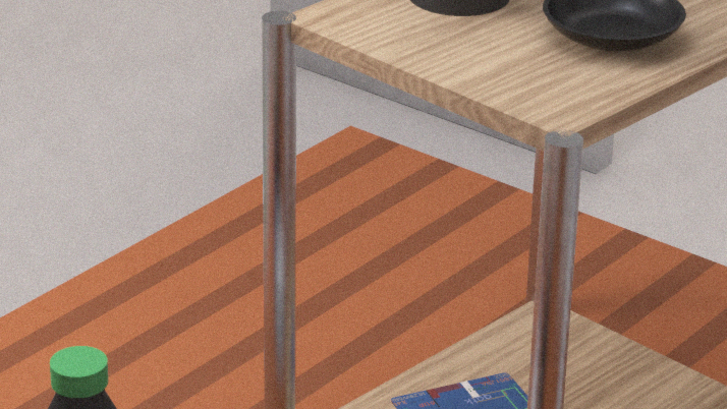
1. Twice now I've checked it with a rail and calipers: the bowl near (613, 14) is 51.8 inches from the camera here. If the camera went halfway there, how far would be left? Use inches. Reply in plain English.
Going by the figure you gave, it's 25.9 inches.
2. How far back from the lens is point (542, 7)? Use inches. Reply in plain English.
Relative to the camera, point (542, 7) sits at a depth of 52.5 inches.
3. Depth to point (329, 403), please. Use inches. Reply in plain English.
Along the camera's viewing axis, point (329, 403) is 60.1 inches out.
